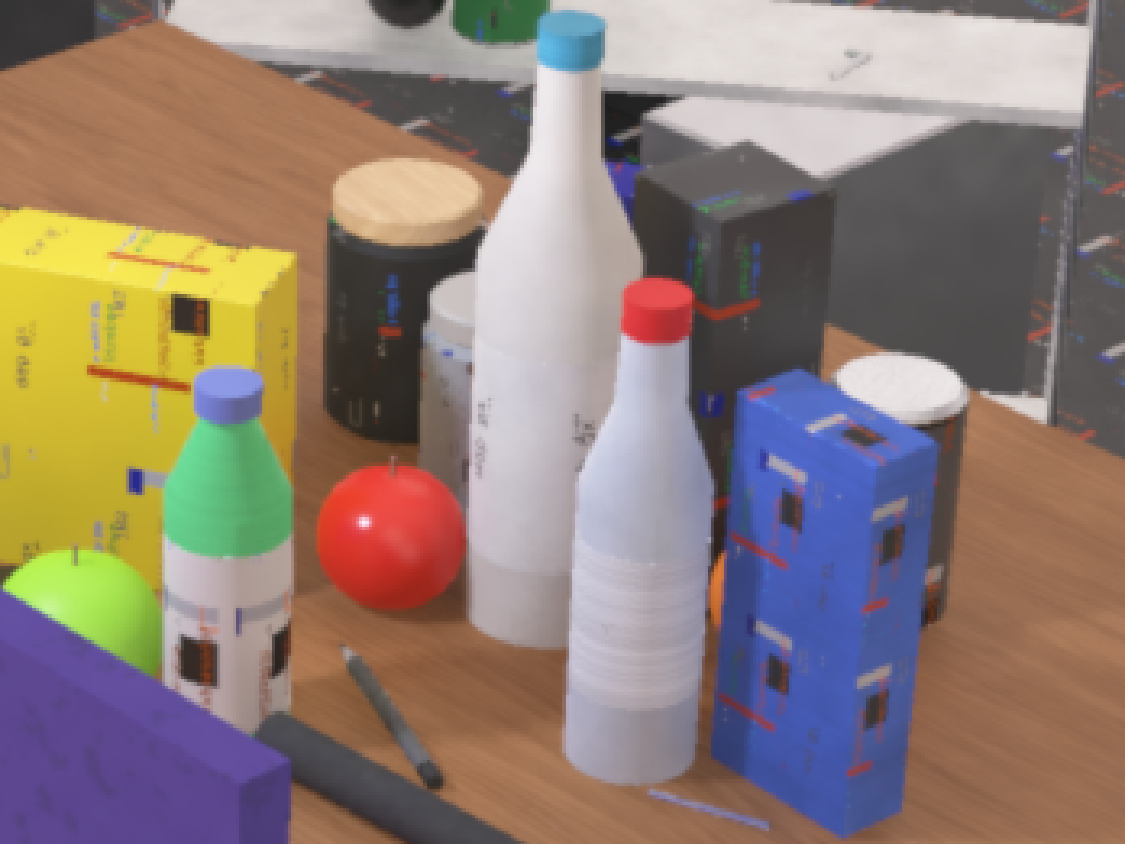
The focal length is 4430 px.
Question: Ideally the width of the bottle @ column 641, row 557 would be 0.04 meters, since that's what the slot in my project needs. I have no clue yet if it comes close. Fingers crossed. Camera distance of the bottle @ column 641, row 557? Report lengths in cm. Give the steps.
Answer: Actual span ~ 5.8 cm
Edge pixels: (578, 528), (710, 535)
Apparent span = sqrt((710 - 578)**2 + (535 - 528)**2) = 132 px
Depth = focal length * actual span / apparent span = 4430 * 5.8 / 132 = 194.7 cm
